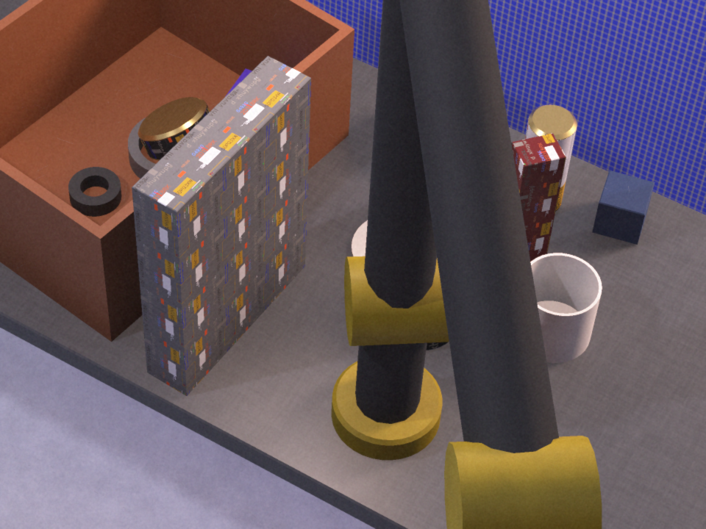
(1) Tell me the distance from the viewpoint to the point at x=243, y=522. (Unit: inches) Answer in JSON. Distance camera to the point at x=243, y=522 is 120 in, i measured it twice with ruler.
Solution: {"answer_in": 120}
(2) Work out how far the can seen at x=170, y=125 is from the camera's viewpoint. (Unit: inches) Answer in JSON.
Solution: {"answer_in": 85.2}
